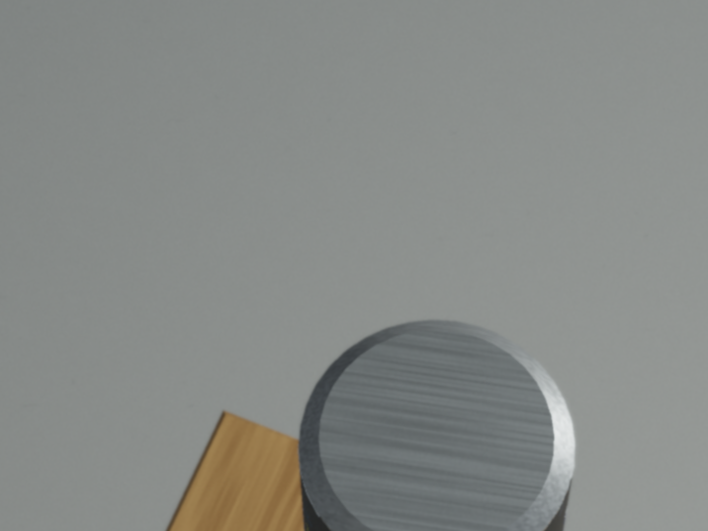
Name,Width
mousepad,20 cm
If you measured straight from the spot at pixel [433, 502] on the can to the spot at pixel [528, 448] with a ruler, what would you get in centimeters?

That's roughly 2.1 cm.

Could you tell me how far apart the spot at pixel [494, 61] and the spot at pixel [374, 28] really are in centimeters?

They're about 7.8 cm apart.

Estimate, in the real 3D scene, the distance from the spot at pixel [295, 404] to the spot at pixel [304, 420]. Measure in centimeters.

About 110.2 cm, straight-line.

